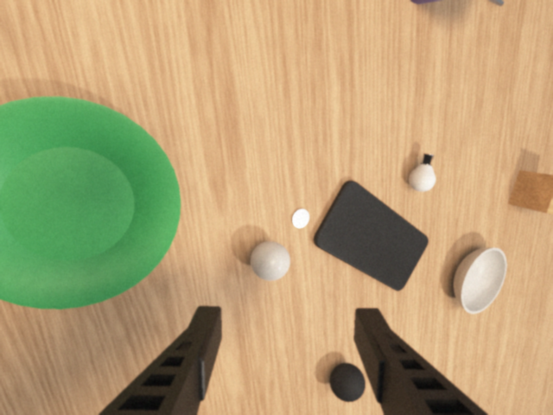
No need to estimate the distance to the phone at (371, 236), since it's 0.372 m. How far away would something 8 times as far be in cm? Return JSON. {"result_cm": 297.6}
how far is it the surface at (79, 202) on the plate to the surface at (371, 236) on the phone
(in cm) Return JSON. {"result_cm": 27.2}
